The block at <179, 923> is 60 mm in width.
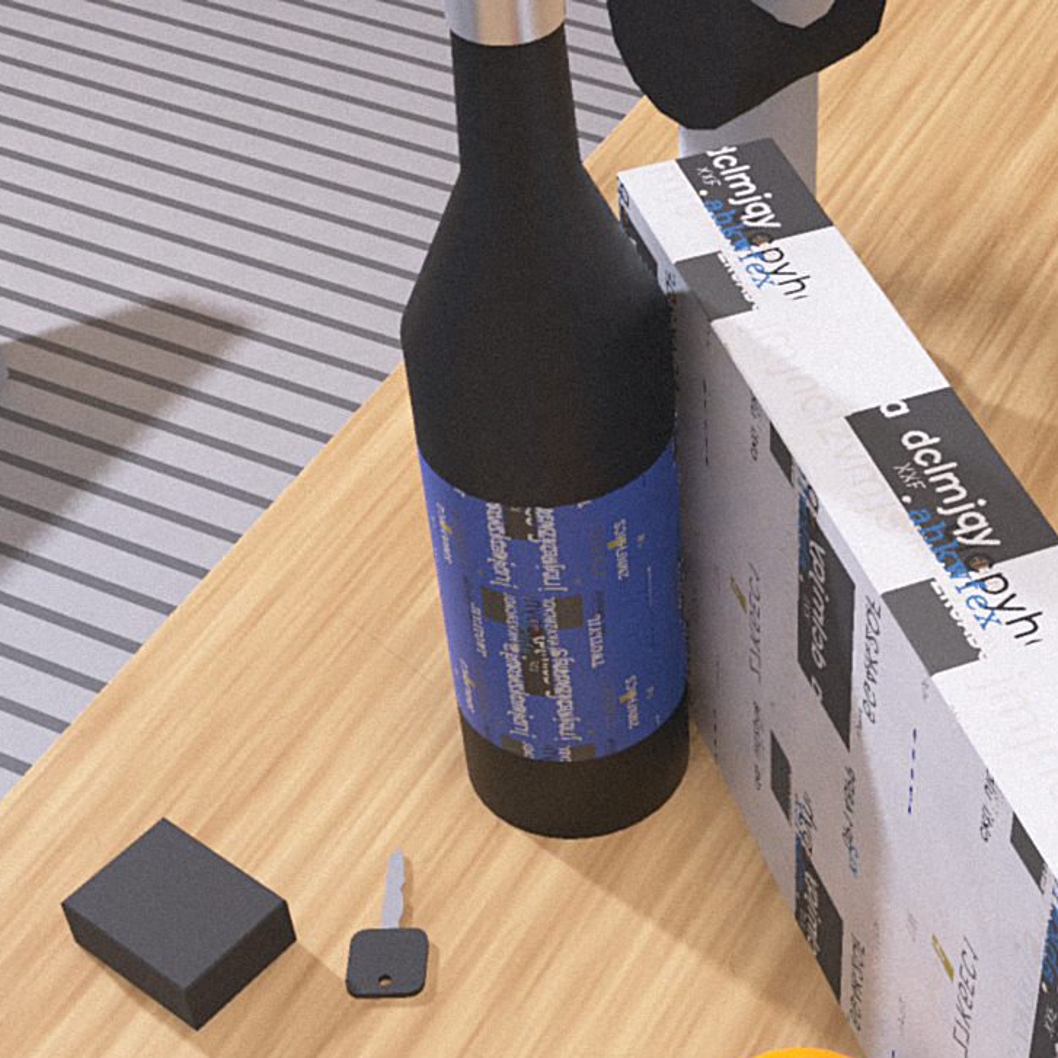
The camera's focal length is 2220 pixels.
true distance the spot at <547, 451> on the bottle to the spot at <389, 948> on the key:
185 mm
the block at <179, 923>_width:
60 mm
